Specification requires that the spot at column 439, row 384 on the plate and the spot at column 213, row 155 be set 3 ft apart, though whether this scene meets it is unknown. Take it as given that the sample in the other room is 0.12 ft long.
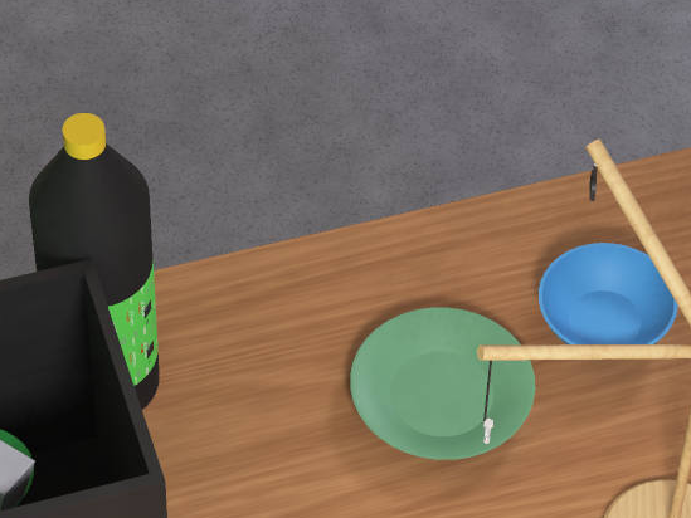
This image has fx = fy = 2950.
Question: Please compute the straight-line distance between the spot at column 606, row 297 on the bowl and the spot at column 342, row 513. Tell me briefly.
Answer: I get 1 ft.

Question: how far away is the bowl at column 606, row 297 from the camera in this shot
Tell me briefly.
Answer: I'd say 7.9 ft.

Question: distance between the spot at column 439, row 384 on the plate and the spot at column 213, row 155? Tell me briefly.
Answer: 3.3 ft

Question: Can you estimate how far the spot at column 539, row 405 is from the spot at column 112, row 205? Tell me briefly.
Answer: I'd say 1.4 ft.

